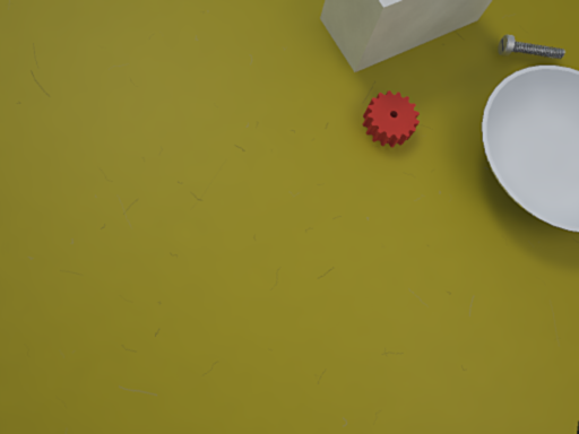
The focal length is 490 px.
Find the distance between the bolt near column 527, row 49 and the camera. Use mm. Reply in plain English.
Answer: Measured from the camera, the bolt near column 527, row 49 is 374 mm away.
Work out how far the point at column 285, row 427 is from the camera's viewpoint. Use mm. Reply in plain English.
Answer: Along the camera's viewing axis, the point at column 285, row 427 is 280 mm out.
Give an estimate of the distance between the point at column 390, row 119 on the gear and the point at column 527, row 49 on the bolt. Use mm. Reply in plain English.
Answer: Measured point to point, the point at column 390, row 119 on the gear and the point at column 527, row 49 on the bolt are 133 mm apart.
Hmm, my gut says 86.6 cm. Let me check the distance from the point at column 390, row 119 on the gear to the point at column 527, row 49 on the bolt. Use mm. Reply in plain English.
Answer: The distance from the point at column 390, row 119 on the gear to the point at column 527, row 49 on the bolt is 133 mm.
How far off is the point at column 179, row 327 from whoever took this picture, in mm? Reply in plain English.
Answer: Measured from the camera, the point at column 179, row 327 is 289 mm away.
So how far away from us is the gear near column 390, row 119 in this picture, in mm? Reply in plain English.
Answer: The camera sees the gear near column 390, row 119 at a depth of 335 mm.
